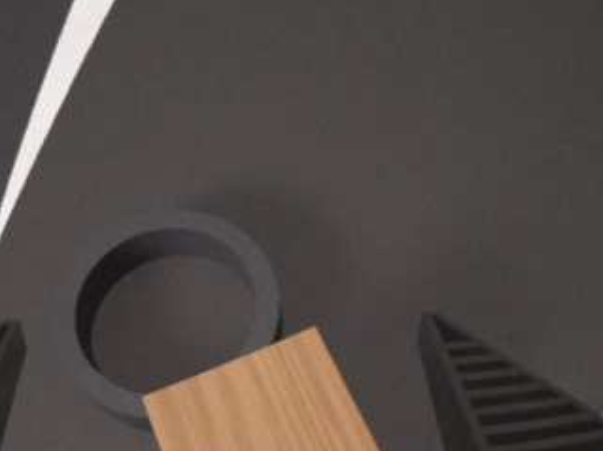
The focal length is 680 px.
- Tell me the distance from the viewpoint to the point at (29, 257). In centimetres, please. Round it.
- About 31 cm
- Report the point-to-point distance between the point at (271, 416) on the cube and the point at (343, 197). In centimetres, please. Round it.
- About 14 cm
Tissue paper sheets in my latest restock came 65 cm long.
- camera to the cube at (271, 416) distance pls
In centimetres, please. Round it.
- About 21 cm
